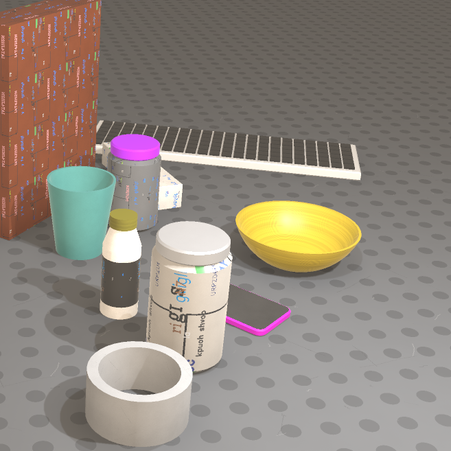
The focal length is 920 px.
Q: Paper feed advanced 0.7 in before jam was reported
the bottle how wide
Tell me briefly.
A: 1.7 in, roughly.
